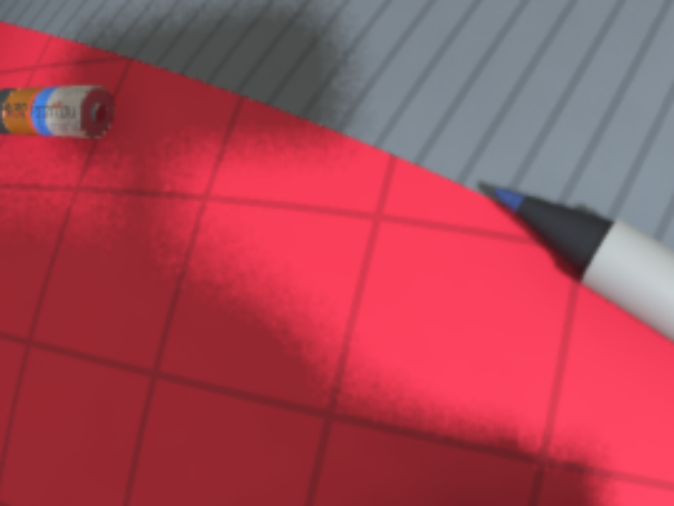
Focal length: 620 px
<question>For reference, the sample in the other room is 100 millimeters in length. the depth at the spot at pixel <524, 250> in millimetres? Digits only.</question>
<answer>120</answer>
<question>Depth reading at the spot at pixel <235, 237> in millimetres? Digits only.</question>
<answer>140</answer>
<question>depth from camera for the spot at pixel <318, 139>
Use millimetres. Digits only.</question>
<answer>143</answer>
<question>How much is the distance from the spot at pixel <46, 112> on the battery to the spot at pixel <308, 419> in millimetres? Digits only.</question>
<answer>110</answer>
